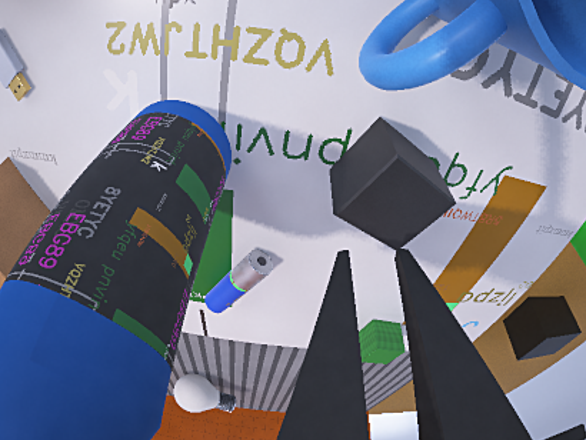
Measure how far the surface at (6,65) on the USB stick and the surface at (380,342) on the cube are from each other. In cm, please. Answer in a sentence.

Between the surface at (6,65) on the USB stick and the surface at (380,342) on the cube, the distance is 32.4 cm.

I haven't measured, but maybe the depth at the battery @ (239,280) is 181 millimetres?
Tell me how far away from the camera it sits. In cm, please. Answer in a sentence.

The distance between the lens and the battery @ (239,280) is 19.8 cm.

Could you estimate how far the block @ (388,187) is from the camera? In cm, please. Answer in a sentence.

The camera sees the block @ (388,187) at a depth of 12.1 cm.

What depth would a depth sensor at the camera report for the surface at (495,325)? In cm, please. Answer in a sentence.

The z-distance from the camera to the surface at (495,325) is 211.2 cm.

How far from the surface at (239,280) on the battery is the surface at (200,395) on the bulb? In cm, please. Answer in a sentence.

From the surface at (200,395) on the bulb to the surface at (239,280) on the battery it is 24.8 cm.

